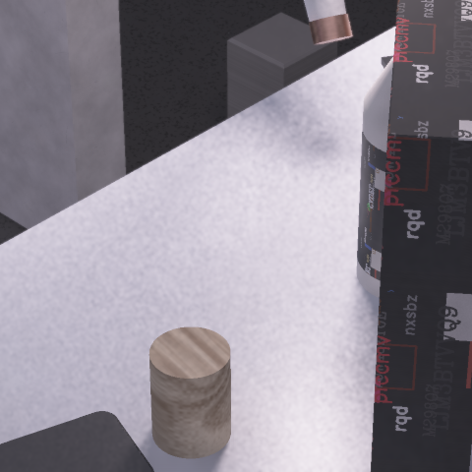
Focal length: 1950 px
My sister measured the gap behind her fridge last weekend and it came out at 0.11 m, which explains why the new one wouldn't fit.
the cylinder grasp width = 0.049 m.
